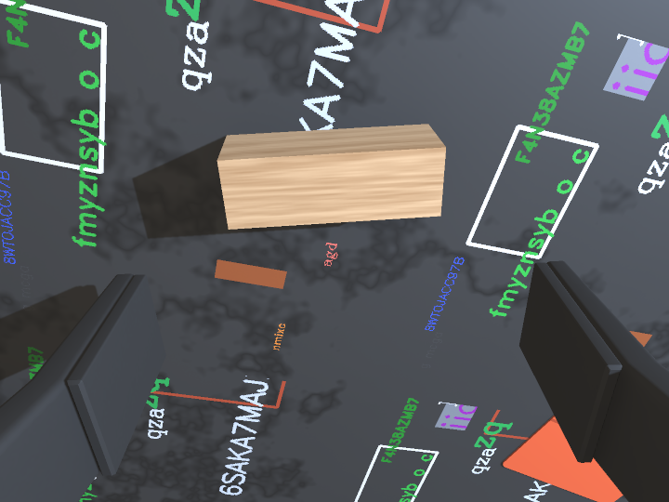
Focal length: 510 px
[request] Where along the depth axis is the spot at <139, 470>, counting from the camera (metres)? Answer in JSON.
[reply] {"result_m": 0.262}
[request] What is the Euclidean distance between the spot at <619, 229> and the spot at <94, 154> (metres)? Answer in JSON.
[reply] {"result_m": 0.203}
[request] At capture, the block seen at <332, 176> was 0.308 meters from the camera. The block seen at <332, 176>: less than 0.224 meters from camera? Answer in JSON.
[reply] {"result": false}
